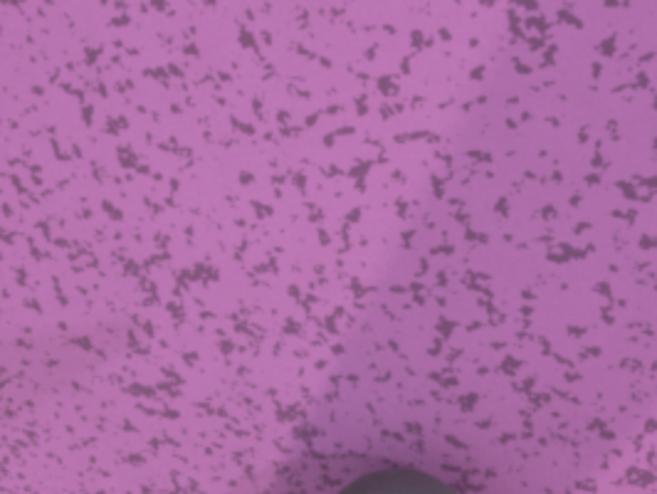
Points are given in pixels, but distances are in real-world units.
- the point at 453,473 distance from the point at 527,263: 0.07 m
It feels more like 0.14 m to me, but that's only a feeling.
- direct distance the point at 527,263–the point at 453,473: 0.07 m
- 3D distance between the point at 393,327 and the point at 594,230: 0.055 m
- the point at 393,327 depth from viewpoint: 0.26 m
